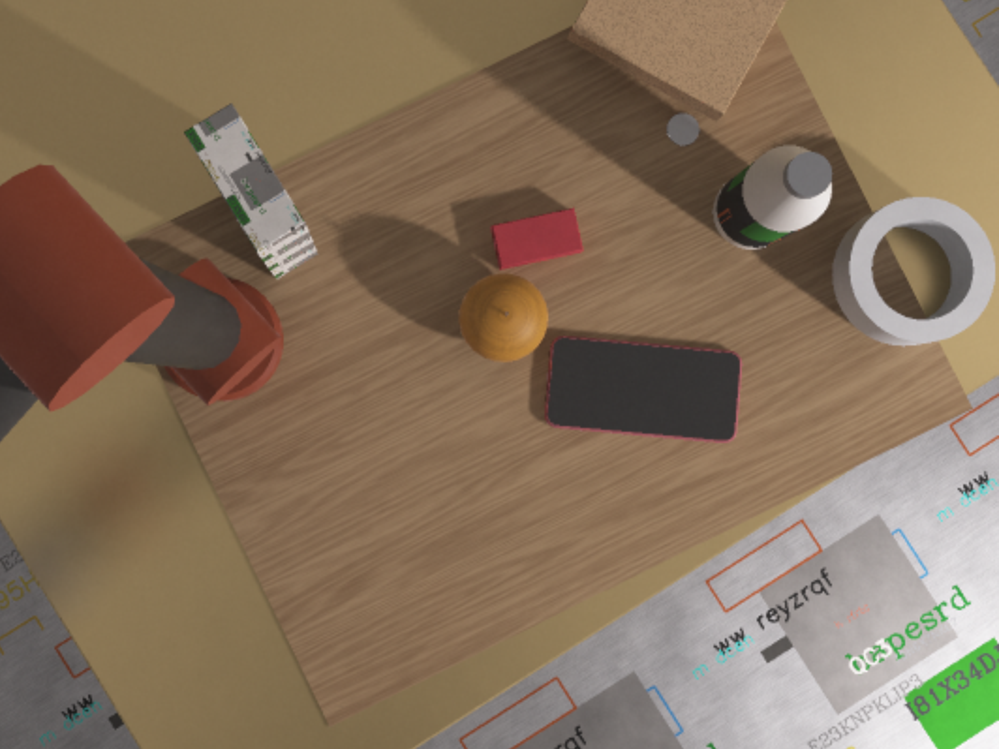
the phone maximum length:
14.8 cm
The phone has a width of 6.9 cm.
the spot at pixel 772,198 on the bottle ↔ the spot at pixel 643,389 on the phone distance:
20 cm
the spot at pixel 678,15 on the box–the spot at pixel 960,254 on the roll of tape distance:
27.9 cm
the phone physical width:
6.9 cm
